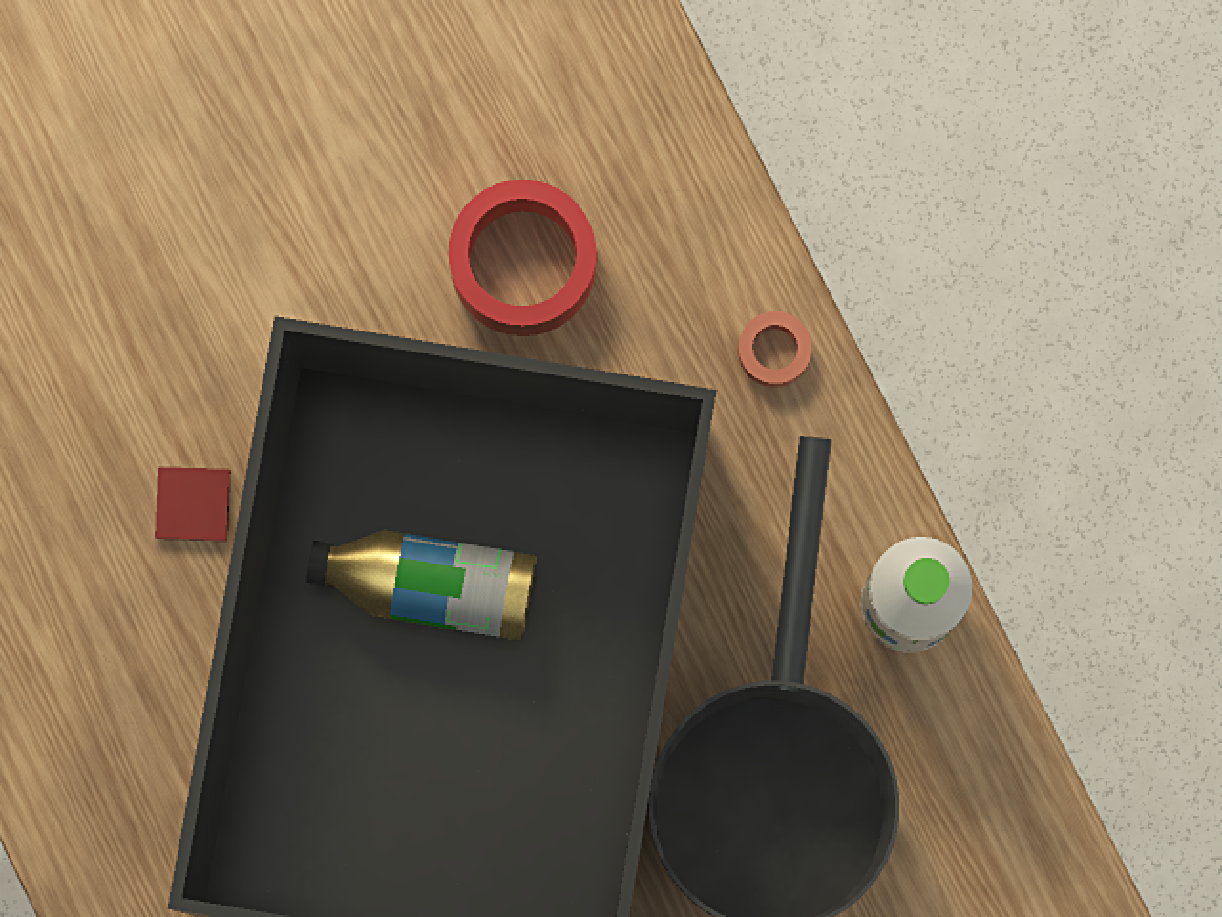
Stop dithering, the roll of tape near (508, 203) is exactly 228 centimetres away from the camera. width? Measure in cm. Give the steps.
Distance from the camera = 228.0 cm (your figure)
Edge pixels: (449, 257), (594, 257)
Size in the image = 594 − 449 = 145 px
Focal length ≈ 4350 px
True size = distance from the camera × size in the image ÷ focal length = 228.0 × 145 ÷ 4350 = 7.6 cm
